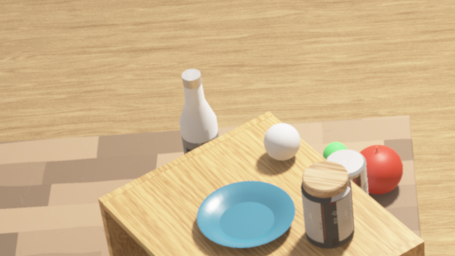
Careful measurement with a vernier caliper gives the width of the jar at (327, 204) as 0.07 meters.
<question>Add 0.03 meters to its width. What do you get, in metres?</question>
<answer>0.1 meters</answer>
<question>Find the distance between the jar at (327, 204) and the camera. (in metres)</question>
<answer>2.41 meters</answer>
